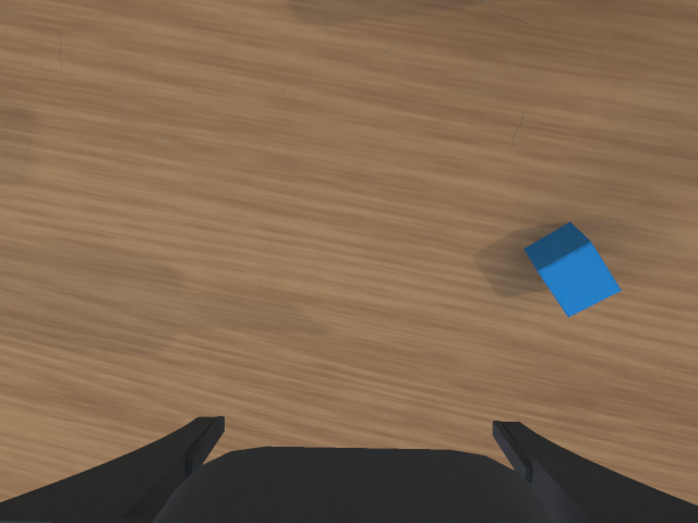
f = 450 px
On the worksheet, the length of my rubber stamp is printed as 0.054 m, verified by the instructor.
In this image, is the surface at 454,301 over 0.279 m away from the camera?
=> no
